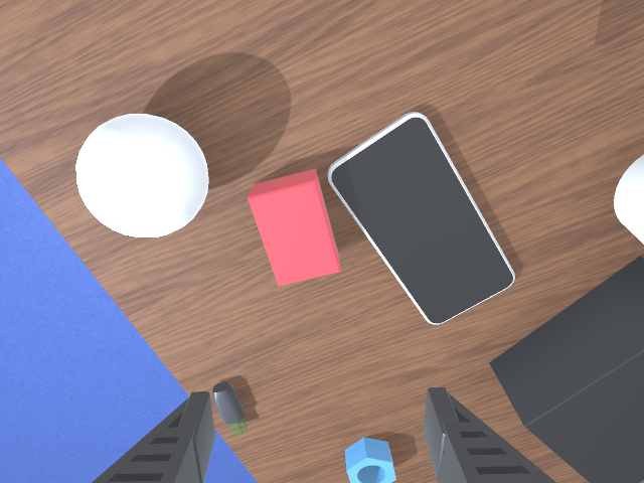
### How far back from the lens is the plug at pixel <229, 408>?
Around 33.7 centimeters.

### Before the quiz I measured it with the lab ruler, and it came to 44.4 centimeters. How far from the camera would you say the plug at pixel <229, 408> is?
Based on your figure, 44.4 centimeters.

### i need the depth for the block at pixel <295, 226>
34.2 centimeters.

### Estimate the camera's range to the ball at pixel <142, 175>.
The camera is 27.1 centimeters from the ball at pixel <142, 175>.

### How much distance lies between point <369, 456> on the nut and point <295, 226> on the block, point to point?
28.6 centimeters

